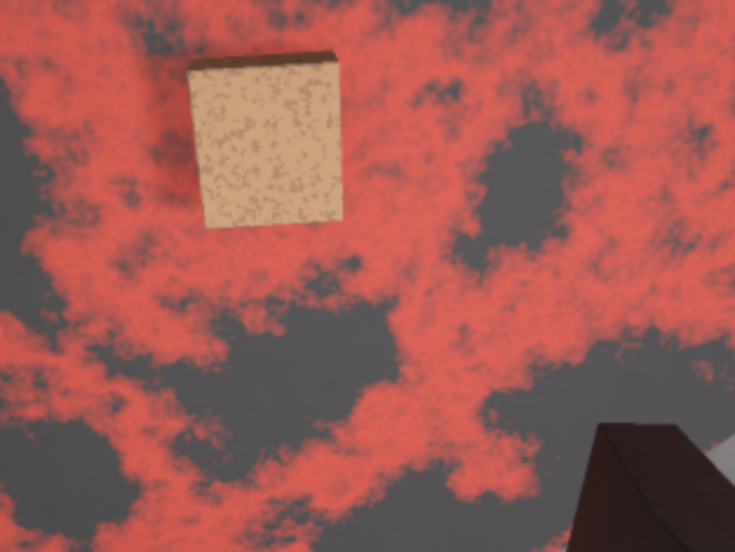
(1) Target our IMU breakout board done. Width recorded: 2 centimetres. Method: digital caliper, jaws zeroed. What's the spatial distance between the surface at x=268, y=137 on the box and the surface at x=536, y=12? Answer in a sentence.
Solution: Between the surface at x=268, y=137 on the box and the surface at x=536, y=12, the distance is 11.9 centimetres.
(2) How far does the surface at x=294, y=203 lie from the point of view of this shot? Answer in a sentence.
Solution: The z-distance from the camera to the surface at x=294, y=203 is 30.4 centimetres.
